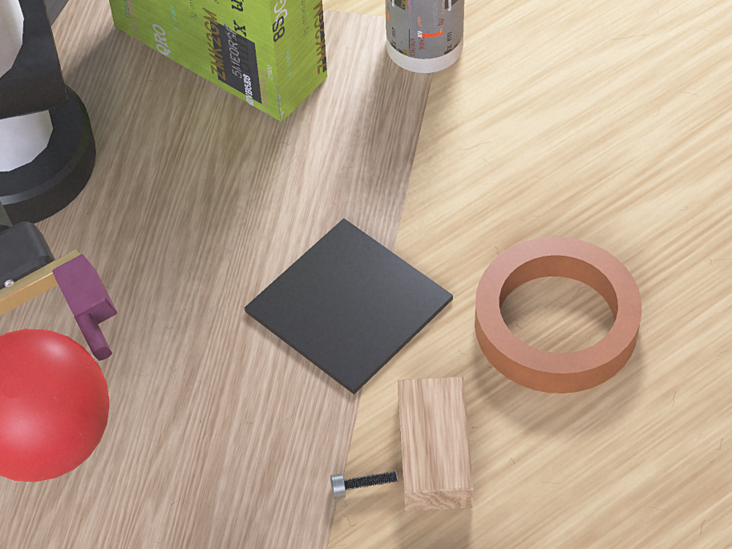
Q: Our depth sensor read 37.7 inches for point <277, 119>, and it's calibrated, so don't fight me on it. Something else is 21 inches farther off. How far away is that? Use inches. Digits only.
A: 58.7
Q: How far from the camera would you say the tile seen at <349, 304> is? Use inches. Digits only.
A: 34.7
